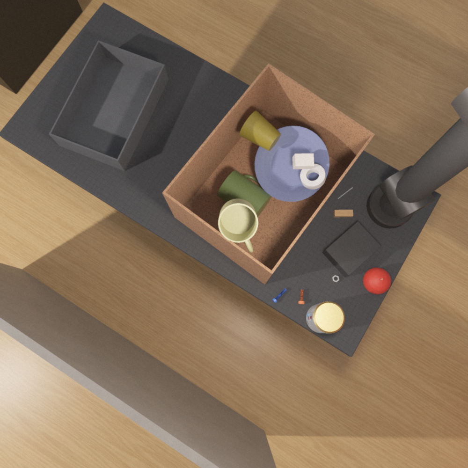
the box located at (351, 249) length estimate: 4.8in
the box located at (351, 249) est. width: 3.4in
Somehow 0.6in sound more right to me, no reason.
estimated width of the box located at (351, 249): 3.4in
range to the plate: 44.9in
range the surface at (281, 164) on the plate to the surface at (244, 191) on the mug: 4.7in
